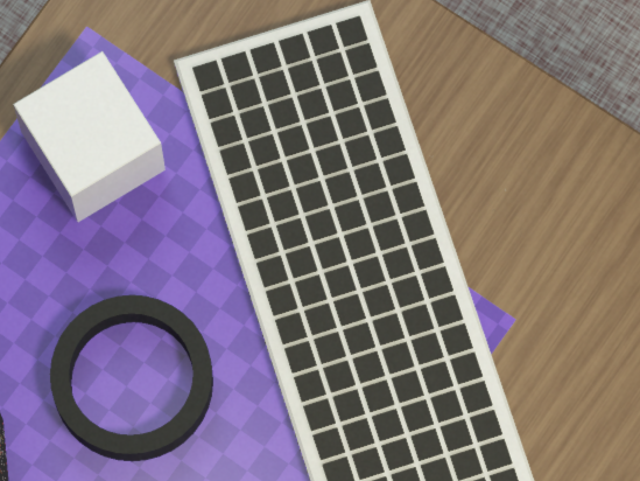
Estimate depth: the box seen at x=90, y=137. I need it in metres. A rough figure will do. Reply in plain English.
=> Roughly 2.3 m.
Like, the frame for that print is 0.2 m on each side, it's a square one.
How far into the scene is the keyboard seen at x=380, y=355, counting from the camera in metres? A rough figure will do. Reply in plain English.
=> Somewhere near 2.4 m.
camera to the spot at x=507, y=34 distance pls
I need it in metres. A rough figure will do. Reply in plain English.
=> Maybe 3.1 m.
